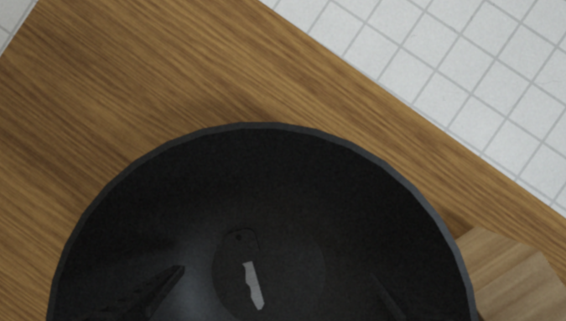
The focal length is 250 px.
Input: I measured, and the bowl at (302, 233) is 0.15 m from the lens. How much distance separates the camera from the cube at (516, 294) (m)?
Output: 0.115 m
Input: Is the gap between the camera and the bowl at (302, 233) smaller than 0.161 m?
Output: yes
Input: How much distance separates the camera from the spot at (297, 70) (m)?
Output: 0.151 m
